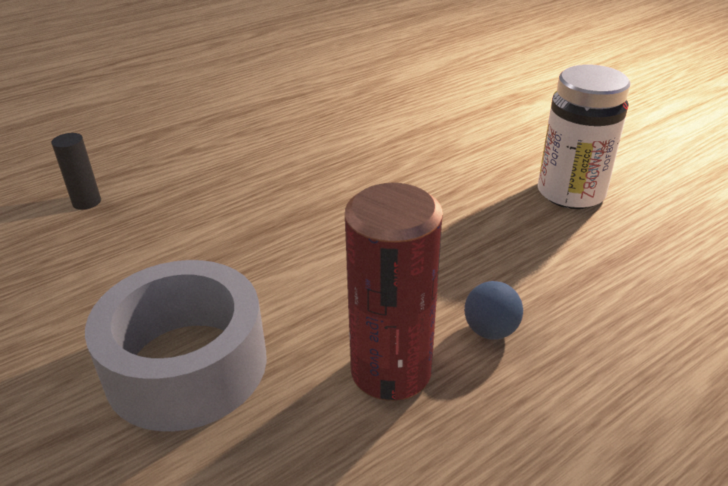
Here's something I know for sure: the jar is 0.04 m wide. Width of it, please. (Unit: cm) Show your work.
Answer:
Physical span = 4.0 cm (given)
Answer: 4.0 cm
